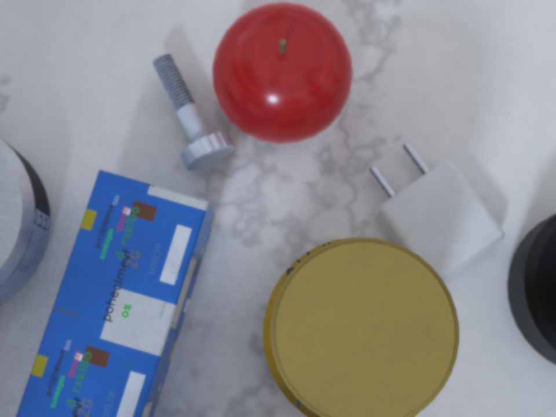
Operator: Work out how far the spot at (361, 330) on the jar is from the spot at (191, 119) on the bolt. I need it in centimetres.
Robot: 15.2 cm
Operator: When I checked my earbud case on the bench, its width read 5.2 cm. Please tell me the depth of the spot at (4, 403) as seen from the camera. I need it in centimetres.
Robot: 38.3 cm
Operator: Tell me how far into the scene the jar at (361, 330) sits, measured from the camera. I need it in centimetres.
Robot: 27.6 cm
